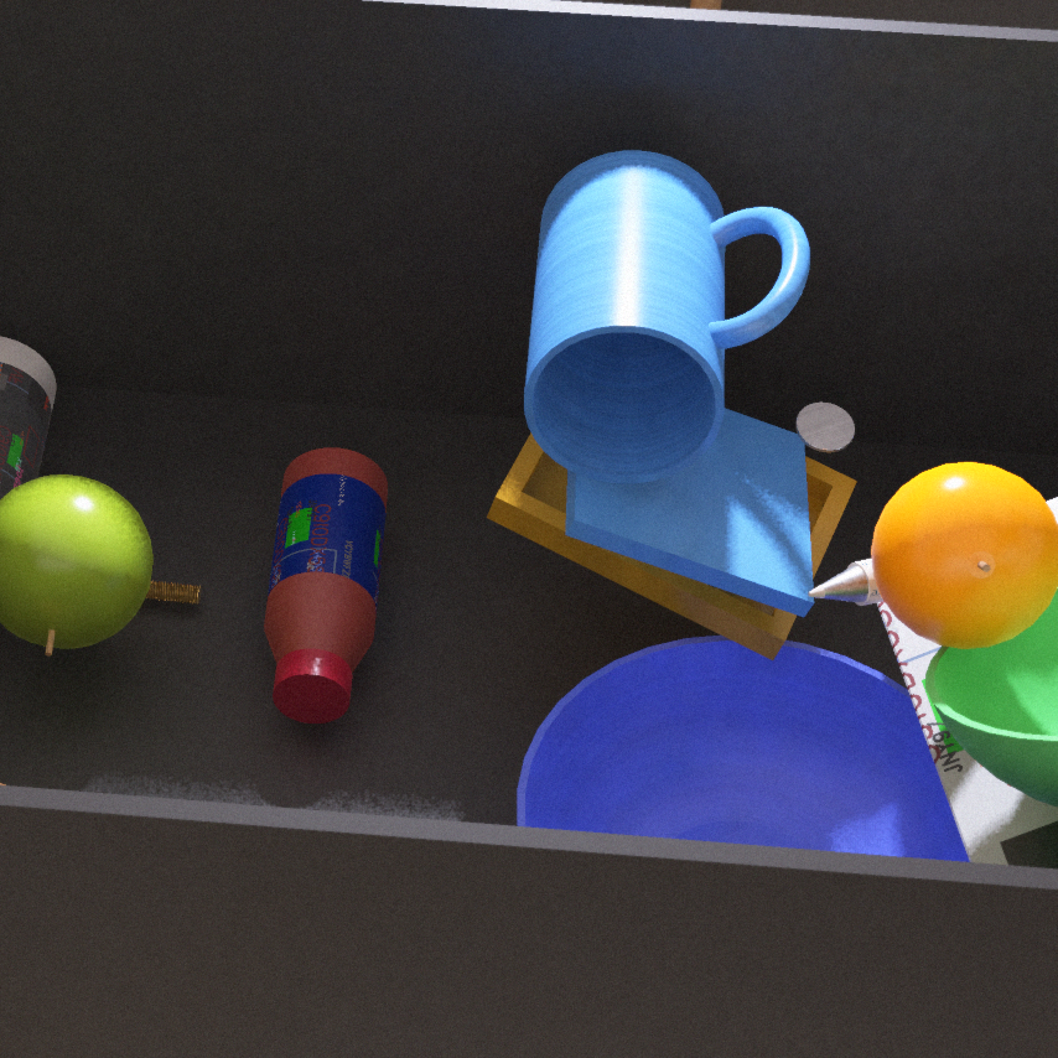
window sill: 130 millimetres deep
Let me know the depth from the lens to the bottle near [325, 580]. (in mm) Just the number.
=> 1084
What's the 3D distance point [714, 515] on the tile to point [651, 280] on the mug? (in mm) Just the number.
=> 96
